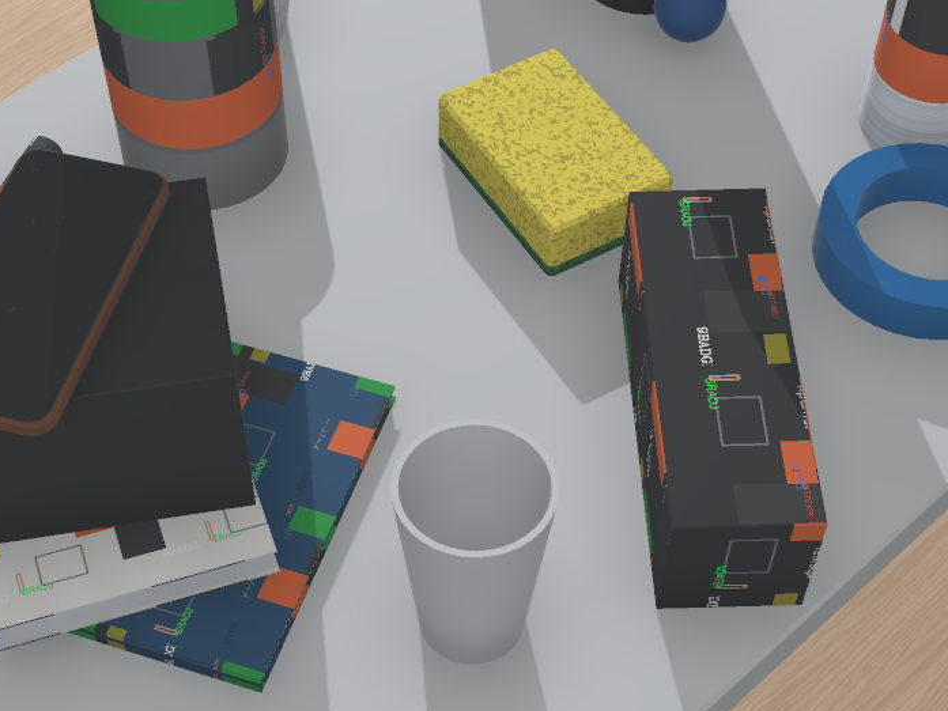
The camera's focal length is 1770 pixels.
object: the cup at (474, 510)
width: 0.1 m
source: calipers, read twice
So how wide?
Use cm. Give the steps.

True size ~ 10.0 cm (from the question)
There's nothing to calculate: the width is 10.0 cm.
